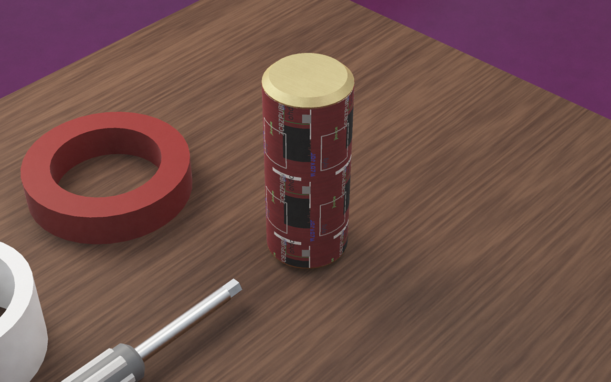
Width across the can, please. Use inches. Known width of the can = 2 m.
That 2 m doesn't fit this picture. I'd estimate 2 in.
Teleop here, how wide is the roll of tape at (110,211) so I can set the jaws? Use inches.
about 4.4 in
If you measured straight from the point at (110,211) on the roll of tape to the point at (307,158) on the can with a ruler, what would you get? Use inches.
about 5.9 in
